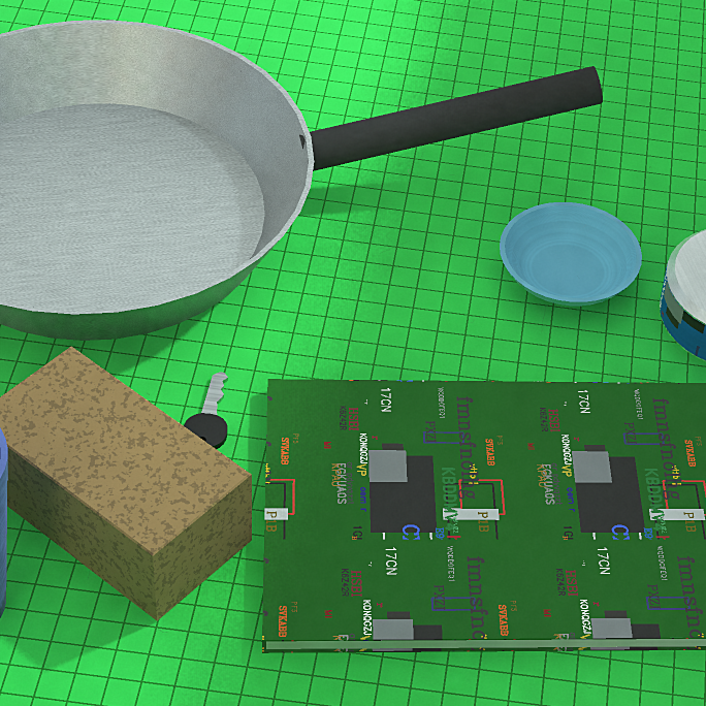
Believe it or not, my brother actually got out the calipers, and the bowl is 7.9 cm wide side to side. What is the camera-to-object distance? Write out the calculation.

Actual size ~ 7.9 cm (your figure)
Edge pixels: (501, 253), (641, 253)
Size in pixels = 641 - 501 = 140 px
Focal length ~ 1990 px
Distance = focal length * actual size / size in pixels = 1990 * 7.9 / 140 = 112.3 cm
